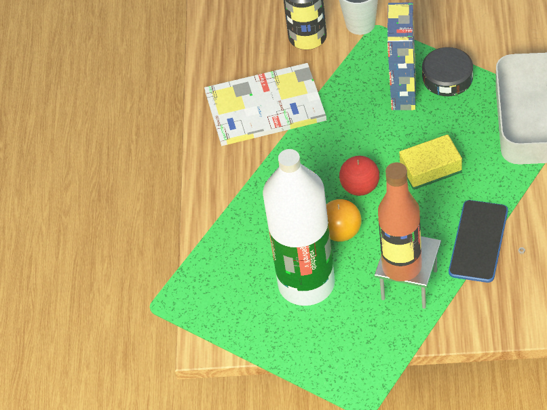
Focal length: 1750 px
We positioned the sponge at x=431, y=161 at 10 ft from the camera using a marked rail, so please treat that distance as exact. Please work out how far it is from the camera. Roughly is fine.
10 ft
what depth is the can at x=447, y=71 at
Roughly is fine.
about 10 ft
